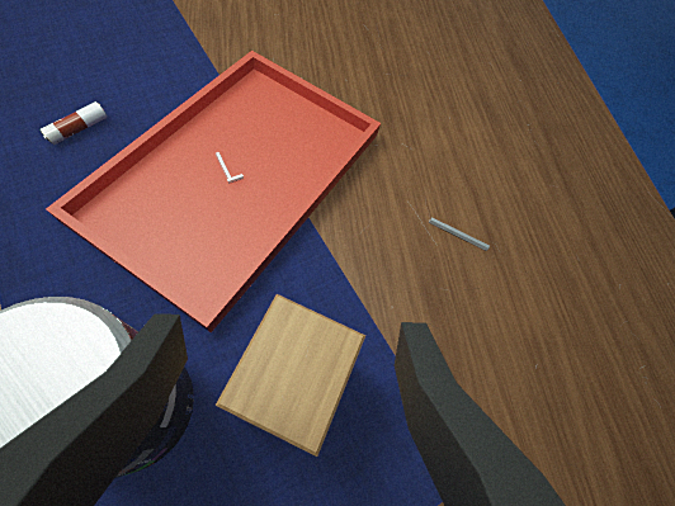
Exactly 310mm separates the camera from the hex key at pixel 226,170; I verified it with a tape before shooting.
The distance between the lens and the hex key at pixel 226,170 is 310mm.
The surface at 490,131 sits 390mm from the camera.
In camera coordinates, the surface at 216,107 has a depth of 346mm.
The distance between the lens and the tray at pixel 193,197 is 298mm.
